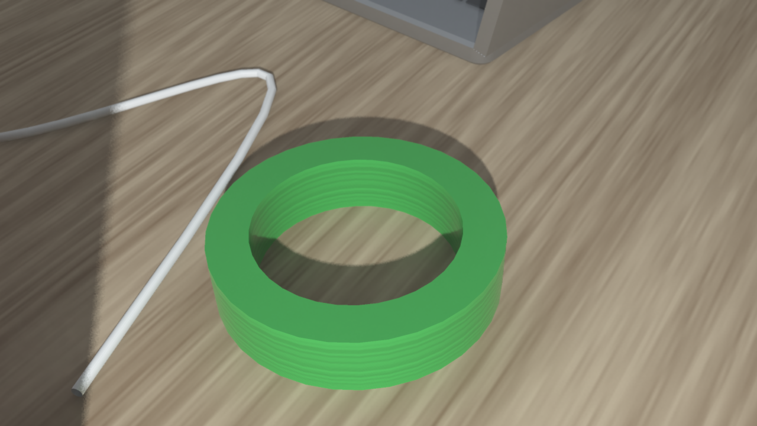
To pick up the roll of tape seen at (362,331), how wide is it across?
10cm, roughly.
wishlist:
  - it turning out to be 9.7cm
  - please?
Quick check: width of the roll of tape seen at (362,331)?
Roughly 10cm.
